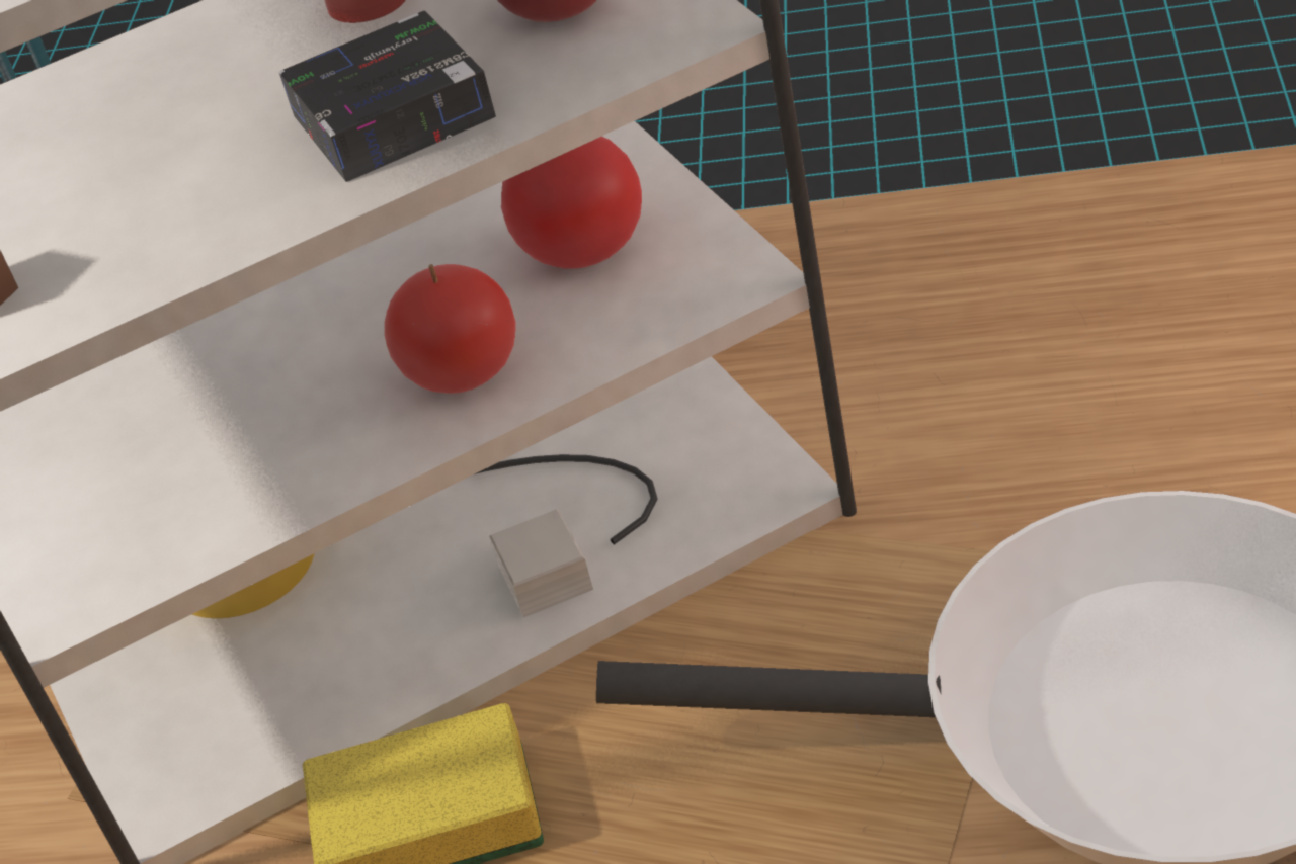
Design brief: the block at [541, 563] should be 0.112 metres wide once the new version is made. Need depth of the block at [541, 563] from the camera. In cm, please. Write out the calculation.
Real span ≈ 4.4 cm
Edge pixels: (504, 577), (578, 547)
Span in pixels = √((578 − 504)² + (577 − 547)²) = 80 px
Focal length ≈ 2130 px
Depth = focal length × real span / span in pixels = 2130 × 4.4 / 80 = 117.2 cm
